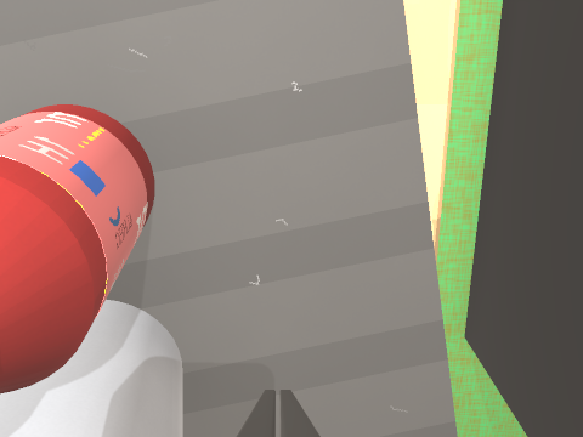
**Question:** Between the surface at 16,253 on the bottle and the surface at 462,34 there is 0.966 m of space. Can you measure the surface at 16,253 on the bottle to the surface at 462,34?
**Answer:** 0.966 m

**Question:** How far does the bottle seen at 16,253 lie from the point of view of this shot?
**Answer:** 0.11 m

